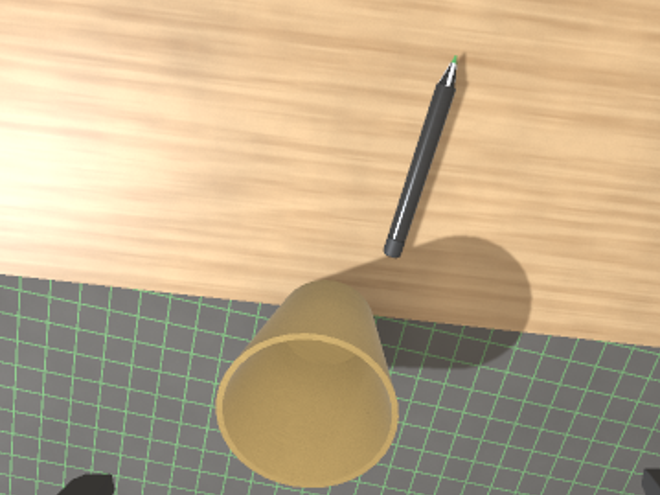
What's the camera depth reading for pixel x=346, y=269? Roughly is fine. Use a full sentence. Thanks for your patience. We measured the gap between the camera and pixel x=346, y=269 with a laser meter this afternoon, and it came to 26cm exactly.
Seen from the camera, pixel x=346, y=269 lies at a depth of 26cm.
